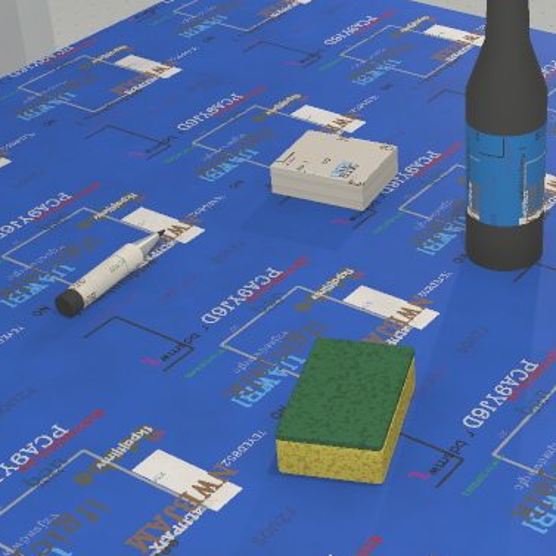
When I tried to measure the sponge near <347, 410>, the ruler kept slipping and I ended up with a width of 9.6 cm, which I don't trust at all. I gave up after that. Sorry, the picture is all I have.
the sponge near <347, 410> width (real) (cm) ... 7.4
